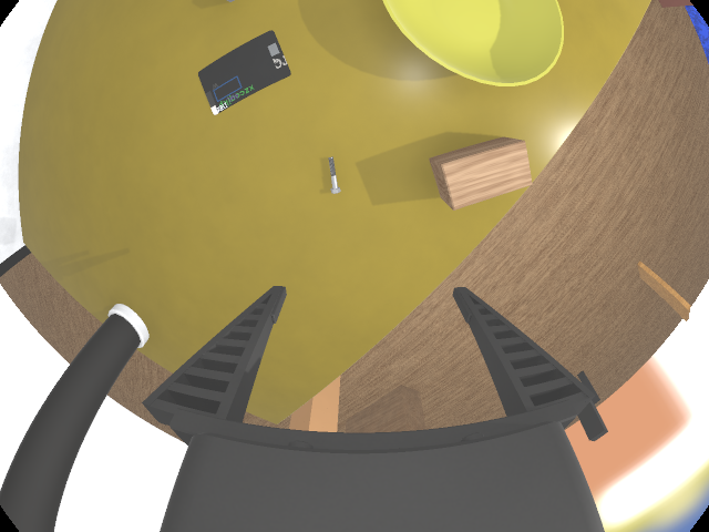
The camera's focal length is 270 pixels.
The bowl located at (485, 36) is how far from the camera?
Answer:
16 cm.
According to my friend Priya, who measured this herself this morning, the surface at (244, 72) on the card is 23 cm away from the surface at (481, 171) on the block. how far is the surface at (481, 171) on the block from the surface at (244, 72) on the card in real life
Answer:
23 cm.
